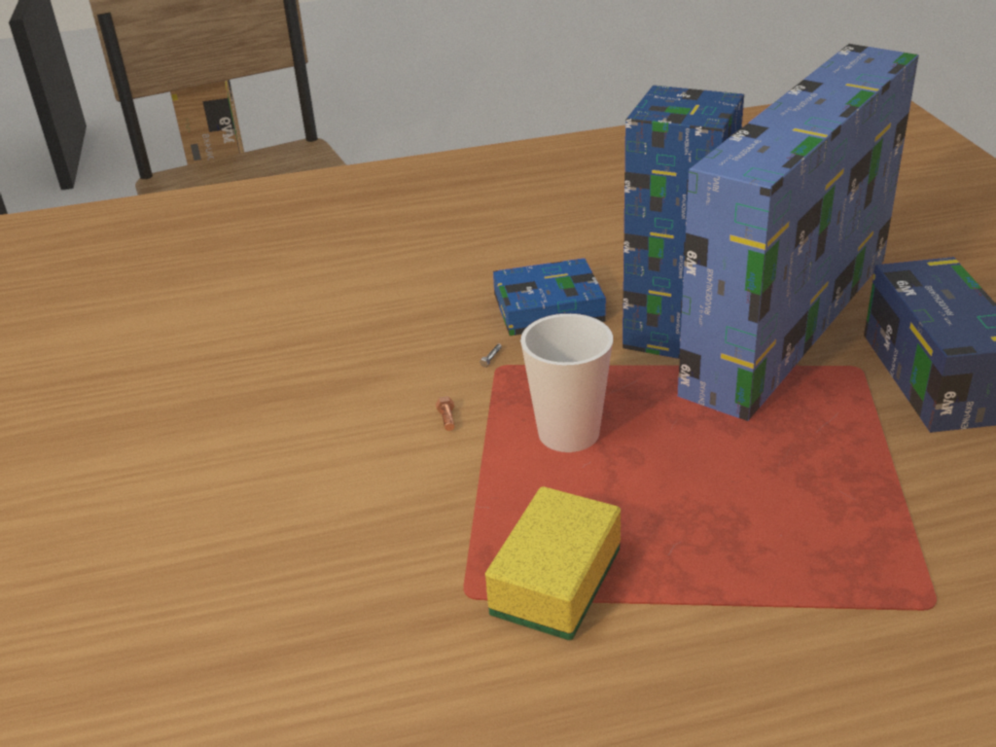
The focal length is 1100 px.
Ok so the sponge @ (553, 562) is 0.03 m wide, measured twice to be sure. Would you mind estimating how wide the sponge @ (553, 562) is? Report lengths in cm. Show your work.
True size ≈ 3.0 cm (given)
No estimate is needed, so the answer is 3.0 cm.
